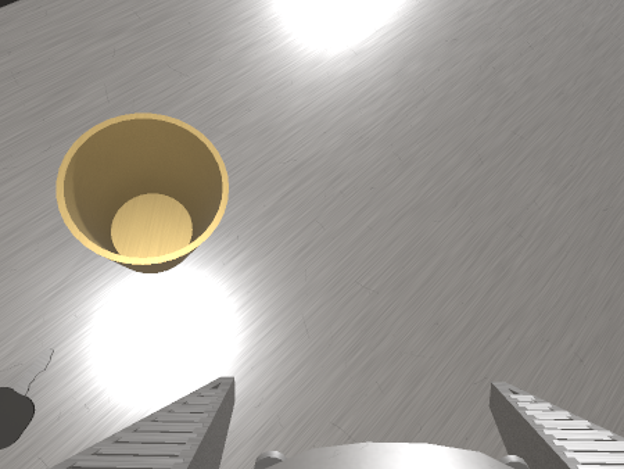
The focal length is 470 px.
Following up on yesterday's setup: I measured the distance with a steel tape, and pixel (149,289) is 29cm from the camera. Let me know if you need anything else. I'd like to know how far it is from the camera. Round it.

29cm from the camera.

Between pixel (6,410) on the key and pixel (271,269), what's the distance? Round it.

I get 16cm.

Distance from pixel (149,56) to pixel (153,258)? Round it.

18cm

